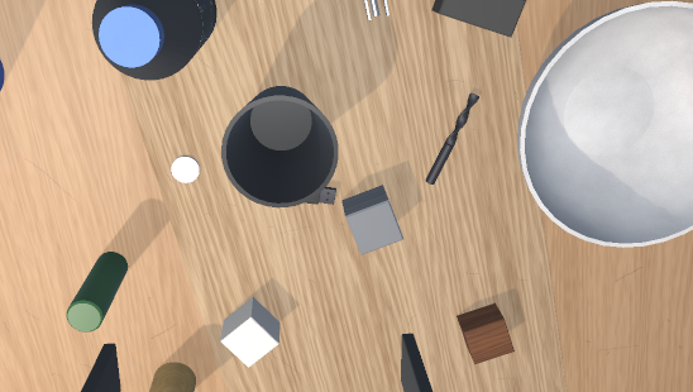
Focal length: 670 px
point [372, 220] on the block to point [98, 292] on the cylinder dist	20 cm
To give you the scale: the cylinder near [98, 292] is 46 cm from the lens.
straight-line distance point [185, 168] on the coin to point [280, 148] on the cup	7 cm
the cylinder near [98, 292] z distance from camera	46 cm
